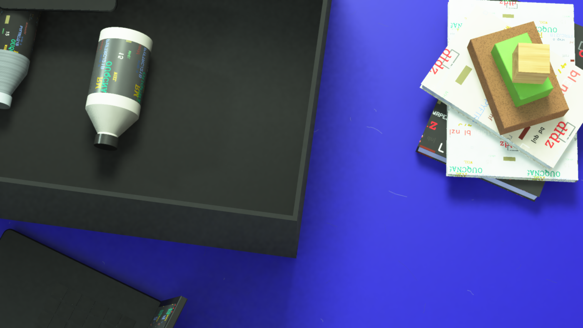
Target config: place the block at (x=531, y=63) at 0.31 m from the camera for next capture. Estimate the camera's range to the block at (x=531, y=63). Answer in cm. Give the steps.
Actual span: about 4.3 cm
Opposite edges: (512, 63), (549, 63)
Span in pixels = 549 - 512 = 37 px
Focal length: about 1020 px
Depth = focal length * actual span / span in pixels = 1020 * 4.3 / 37 = 118.5 cm
